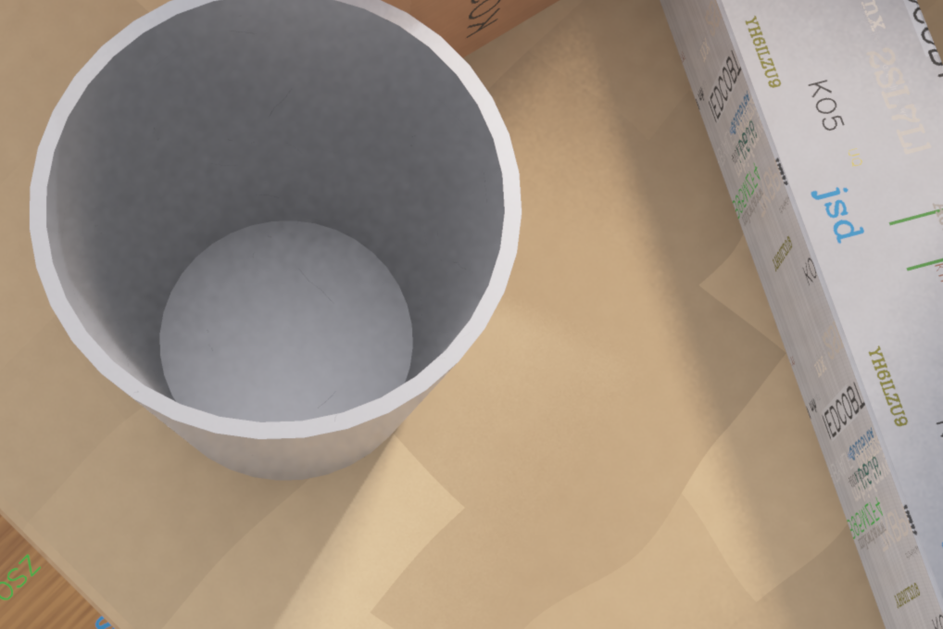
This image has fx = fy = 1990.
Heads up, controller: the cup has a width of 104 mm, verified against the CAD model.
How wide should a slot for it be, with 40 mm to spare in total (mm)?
144 mm
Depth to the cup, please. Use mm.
531 mm
